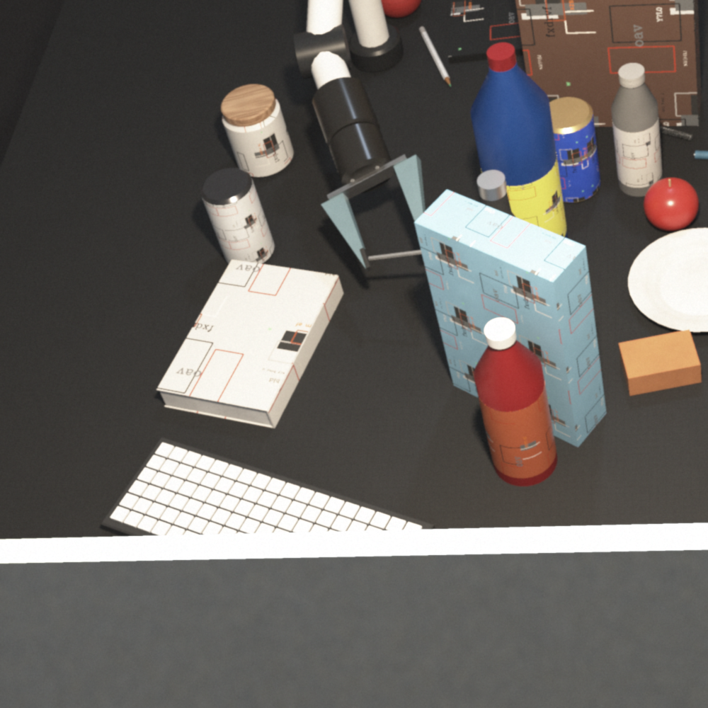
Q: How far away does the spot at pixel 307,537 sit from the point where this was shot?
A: About 103 centimetres from the camera.
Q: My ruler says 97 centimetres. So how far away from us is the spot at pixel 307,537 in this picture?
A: 97 centimetres, going by the figure you gave.
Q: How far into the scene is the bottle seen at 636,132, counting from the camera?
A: 166 centimetres.
